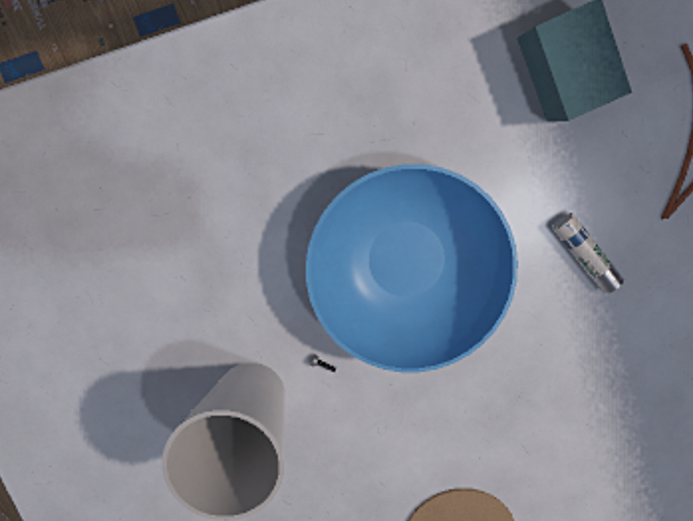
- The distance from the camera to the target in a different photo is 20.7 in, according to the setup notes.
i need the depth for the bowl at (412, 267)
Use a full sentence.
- The distance from the camera to the bowl at (412, 267) is 18.6 in.
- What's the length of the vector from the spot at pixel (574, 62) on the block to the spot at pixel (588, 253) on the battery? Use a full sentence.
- The vector from the spot at pixel (574, 62) on the block to the spot at pixel (588, 253) on the battery has a length of 5.3 in.
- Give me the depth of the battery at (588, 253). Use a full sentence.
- Along the camera's viewing axis, the battery at (588, 253) is 17.9 in out.
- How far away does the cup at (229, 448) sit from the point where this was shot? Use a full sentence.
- Along the camera's viewing axis, the cup at (229, 448) is 18.1 in out.
